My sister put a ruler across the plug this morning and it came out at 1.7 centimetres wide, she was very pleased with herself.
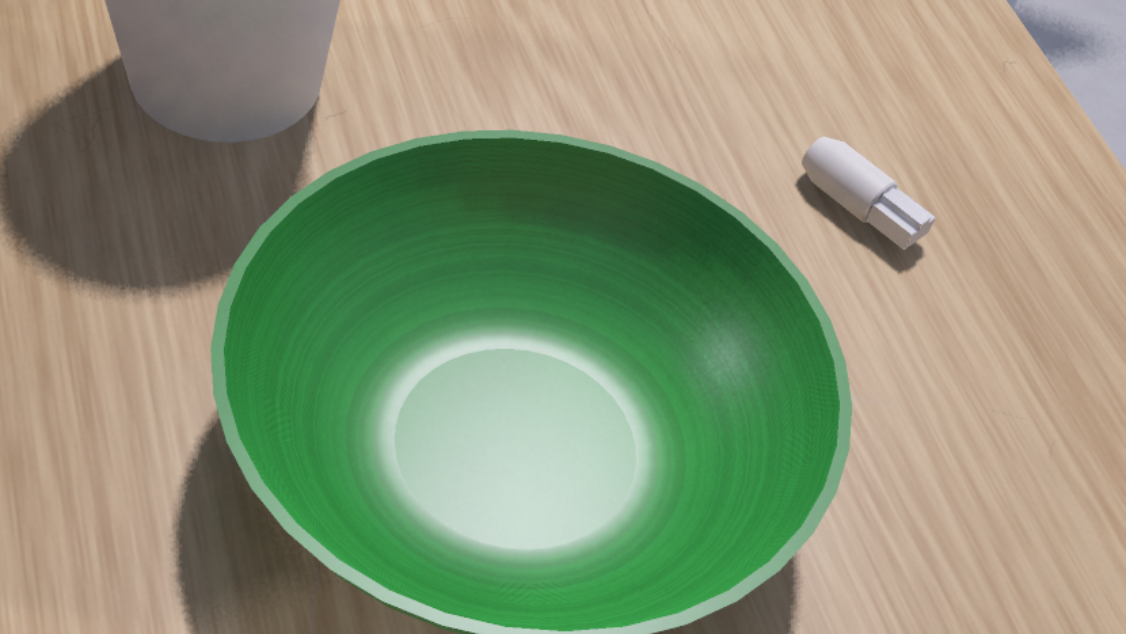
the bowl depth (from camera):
45.7 centimetres
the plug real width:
1.7 centimetres
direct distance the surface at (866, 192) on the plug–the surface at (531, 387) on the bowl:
14.4 centimetres
